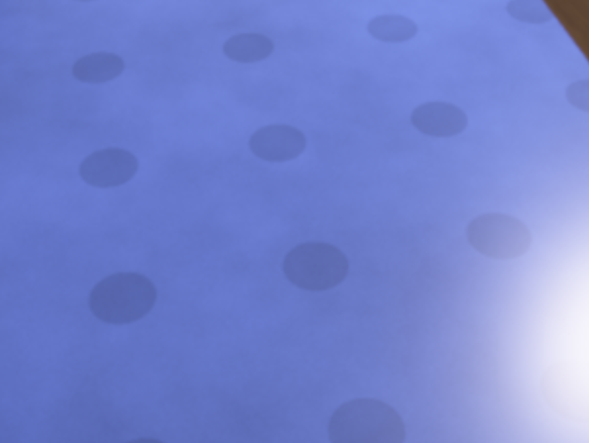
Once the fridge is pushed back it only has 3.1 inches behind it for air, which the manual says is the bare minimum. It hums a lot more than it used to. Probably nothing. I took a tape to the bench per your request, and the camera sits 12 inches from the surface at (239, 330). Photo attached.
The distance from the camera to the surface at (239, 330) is 12 inches.
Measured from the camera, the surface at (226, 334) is 12 inches away.
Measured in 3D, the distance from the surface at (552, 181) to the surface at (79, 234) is 6.6 inches.
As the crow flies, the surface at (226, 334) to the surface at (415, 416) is 2.5 inches.
